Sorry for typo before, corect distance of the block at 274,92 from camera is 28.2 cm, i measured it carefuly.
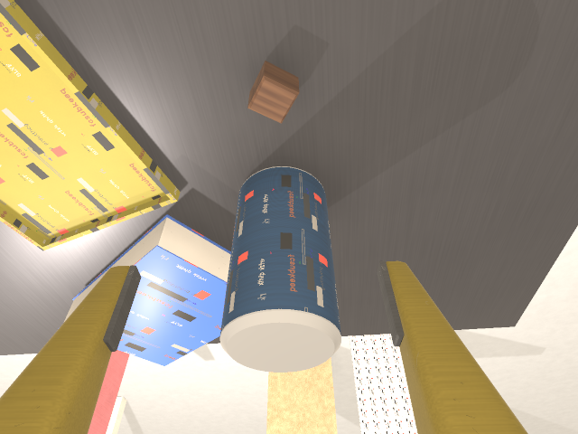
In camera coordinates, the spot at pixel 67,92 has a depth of 30.8 cm.
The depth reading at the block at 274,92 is 28.2 cm.
